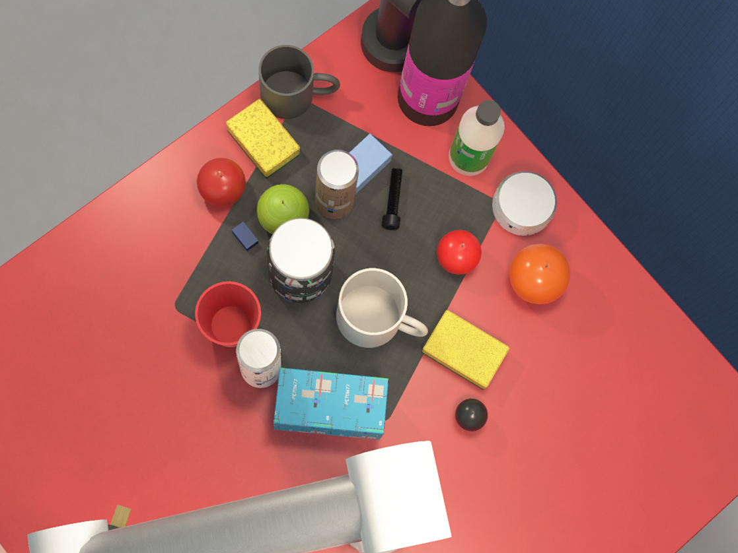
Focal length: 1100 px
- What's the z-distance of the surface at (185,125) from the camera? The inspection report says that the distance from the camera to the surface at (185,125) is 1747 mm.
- 1747 mm.
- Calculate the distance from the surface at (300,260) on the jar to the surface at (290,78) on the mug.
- 248 mm.
